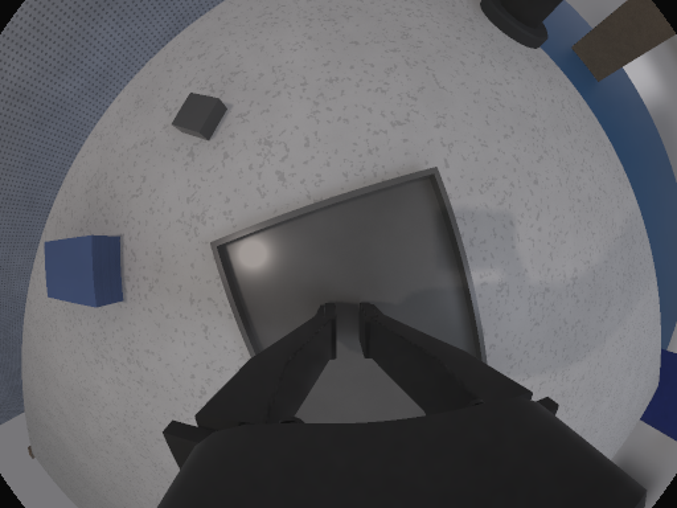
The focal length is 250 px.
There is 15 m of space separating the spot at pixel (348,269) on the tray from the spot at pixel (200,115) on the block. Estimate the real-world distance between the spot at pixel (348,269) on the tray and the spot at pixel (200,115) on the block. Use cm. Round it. It looks closer to 15 cm, so I'd double-check that 15 m.
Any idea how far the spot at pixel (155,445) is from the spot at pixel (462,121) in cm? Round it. ~43 cm
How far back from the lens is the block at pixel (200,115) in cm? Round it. ~14 cm
